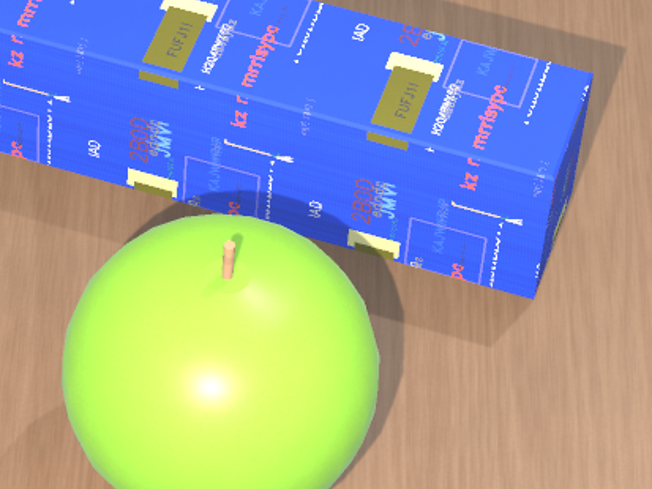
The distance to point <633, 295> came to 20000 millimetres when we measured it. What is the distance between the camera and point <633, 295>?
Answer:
Roughly 835 millimetres. The 20000 millimetres figure must have the wrong number or unit.
